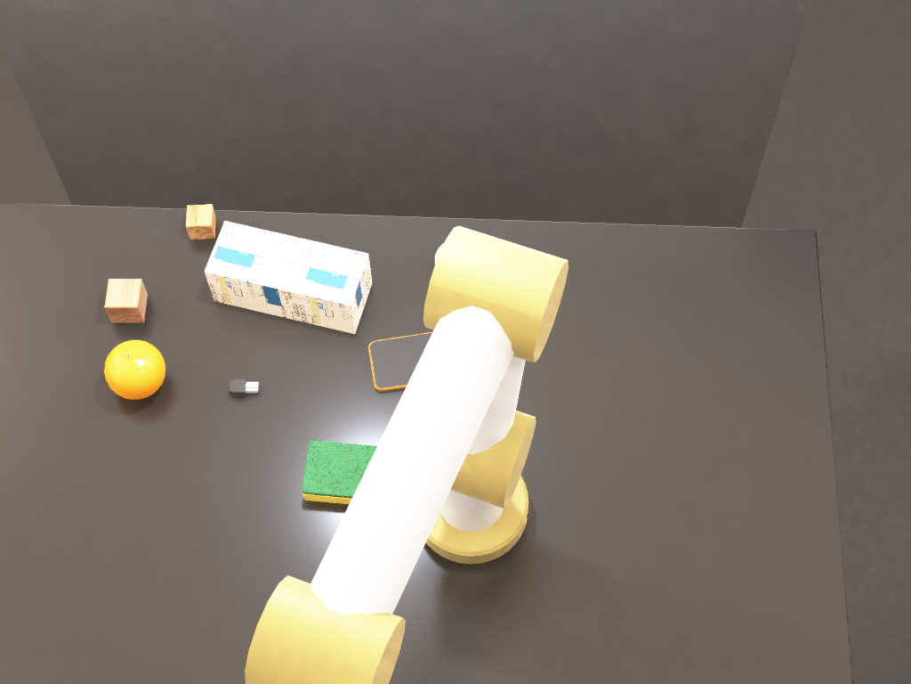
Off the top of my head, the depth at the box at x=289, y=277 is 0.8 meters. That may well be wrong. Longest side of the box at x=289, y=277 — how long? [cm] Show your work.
Distance from the camera ≈ 180.6 cm
Edges: (210, 258), (368, 295)
Size in the image = √((368 − 210)² + (295 − 258)²) = 162 px
Focal length ≈ 1450 px
Real size = distance from the camera × size in the image / focal length = 180.6 × 162 / 1450 = 20.2 cm
